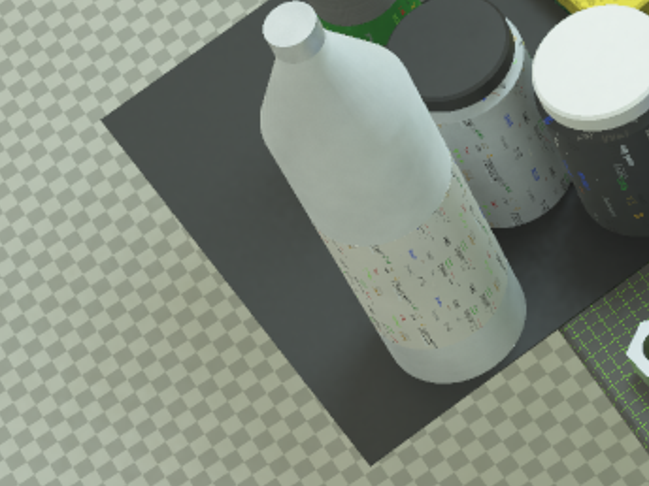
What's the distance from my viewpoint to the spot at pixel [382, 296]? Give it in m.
approximately 2.2 meters
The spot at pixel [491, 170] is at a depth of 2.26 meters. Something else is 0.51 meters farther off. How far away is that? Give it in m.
2.77 meters
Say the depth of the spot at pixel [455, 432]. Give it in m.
approximately 3.1 meters
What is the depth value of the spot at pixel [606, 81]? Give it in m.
approximately 2.19 meters
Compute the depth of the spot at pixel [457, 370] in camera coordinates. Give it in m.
approximately 2.26 meters
